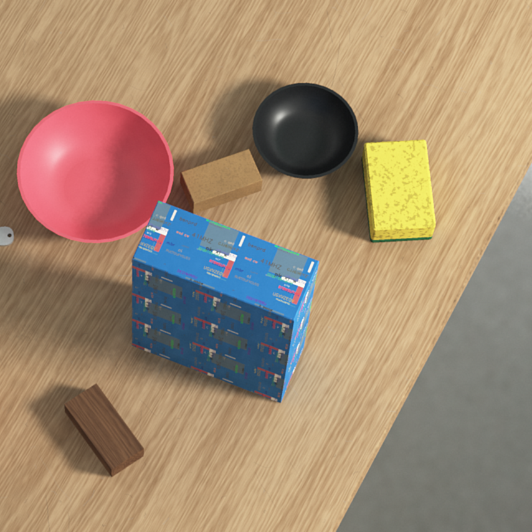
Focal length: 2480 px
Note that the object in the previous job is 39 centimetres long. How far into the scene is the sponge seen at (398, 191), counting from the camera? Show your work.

True span ≈ 9.5 cm
Opposite edges: (393, 141), (403, 240)
Span in pixels = √((403 - 393)² + (240 - 141)²) = 100 px
Distance = focal length · true span / span in pixels = 2480 · 9.5 / 100 = 235.6 cm
